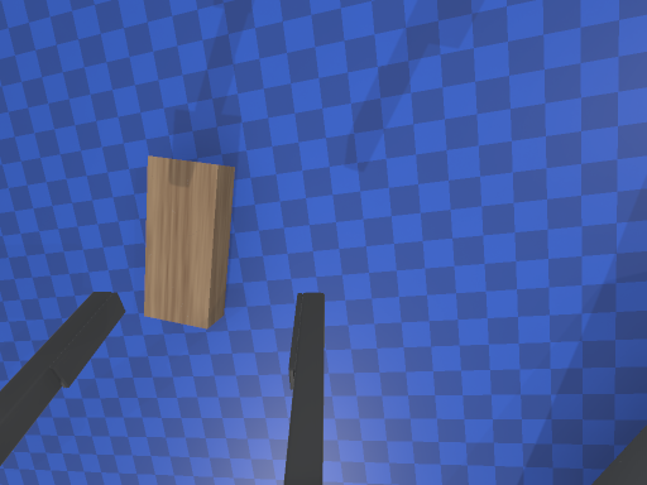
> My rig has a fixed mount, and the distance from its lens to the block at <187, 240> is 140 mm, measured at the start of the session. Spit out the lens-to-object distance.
140 mm
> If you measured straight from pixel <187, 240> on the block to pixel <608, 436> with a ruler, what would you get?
approximately 201 mm
